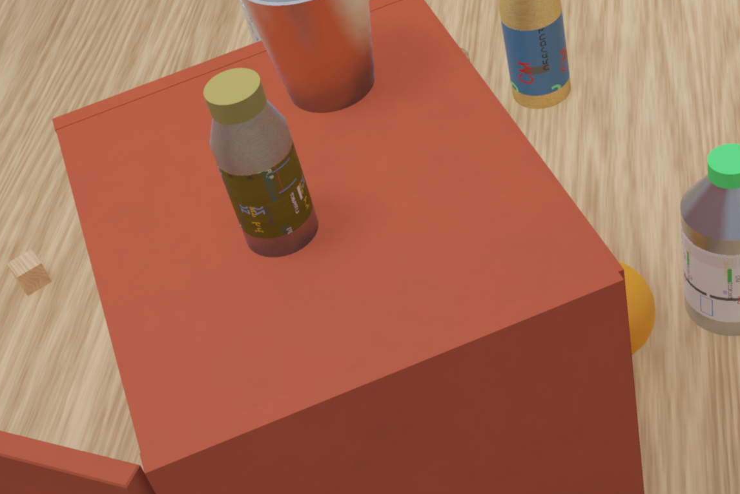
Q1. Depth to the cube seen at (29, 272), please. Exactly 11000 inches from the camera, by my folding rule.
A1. 11000 inches can't be right. It looks like about 42.5 inches.

